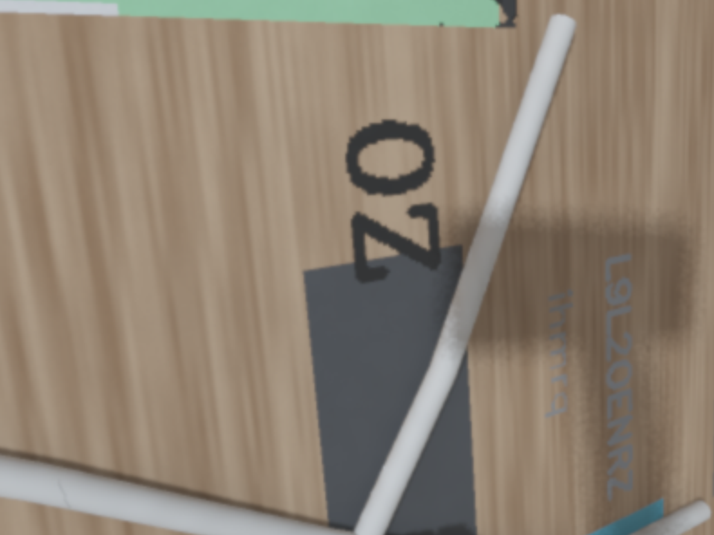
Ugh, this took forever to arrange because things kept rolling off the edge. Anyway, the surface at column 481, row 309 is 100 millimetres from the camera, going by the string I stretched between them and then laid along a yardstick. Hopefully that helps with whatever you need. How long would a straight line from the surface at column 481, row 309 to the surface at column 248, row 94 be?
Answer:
45 millimetres
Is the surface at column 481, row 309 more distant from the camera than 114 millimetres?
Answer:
No
